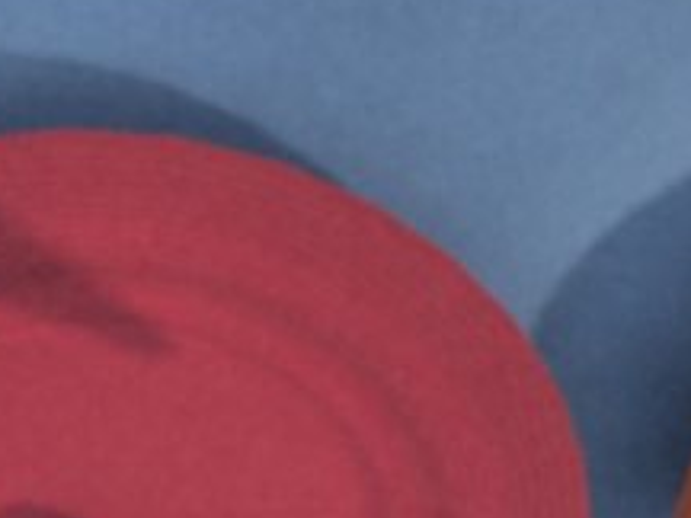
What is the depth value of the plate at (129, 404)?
Approx. 203 millimetres
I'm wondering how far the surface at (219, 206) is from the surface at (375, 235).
Approx. 30 millimetres
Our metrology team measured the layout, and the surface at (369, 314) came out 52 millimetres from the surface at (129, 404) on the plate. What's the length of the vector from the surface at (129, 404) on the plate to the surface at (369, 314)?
52 millimetres
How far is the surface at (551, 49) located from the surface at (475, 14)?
Approx. 15 millimetres
